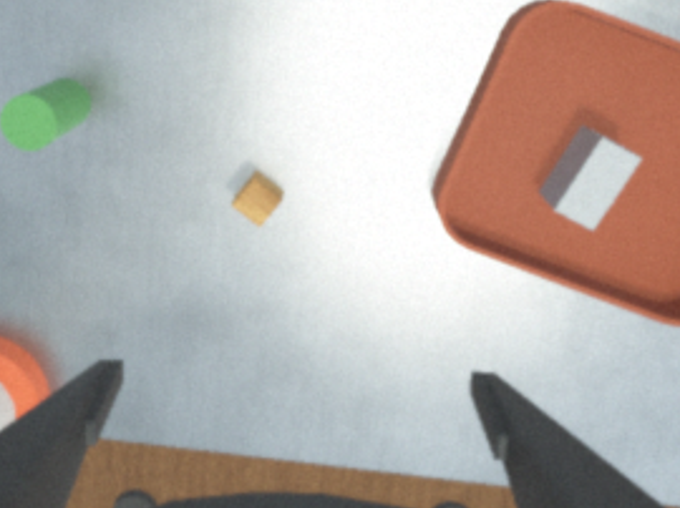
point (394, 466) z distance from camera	53.1 centimetres.
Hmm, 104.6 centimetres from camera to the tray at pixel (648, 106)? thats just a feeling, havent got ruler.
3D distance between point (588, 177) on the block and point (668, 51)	8.8 centimetres.
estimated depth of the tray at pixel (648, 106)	44.1 centimetres.
